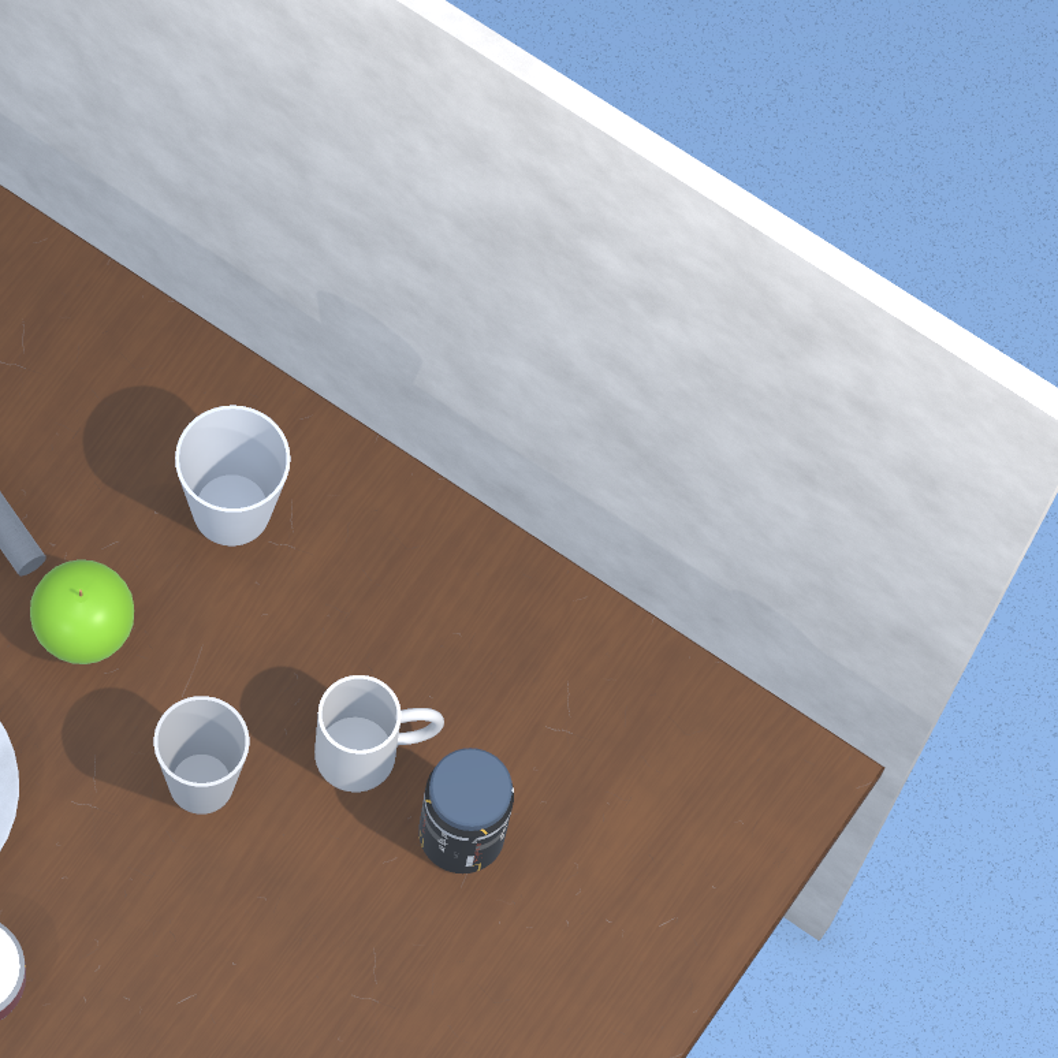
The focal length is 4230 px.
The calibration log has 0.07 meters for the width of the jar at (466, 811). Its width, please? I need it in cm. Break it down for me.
Physical size = 7.0 cm, as given
Answer: 7.0 cm
